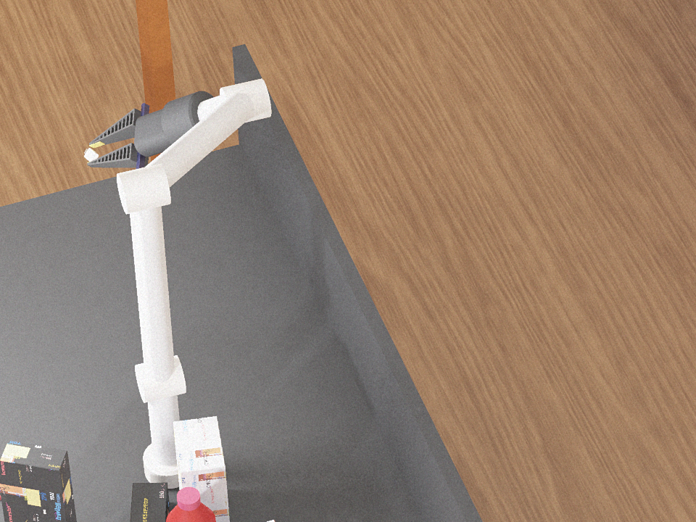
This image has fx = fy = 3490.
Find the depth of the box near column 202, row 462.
The box near column 202, row 462 sits 4.59 m from the camera.
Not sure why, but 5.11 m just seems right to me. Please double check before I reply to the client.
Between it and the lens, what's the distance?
The camera sees the box near column 202, row 462 at a depth of 4.59 m.
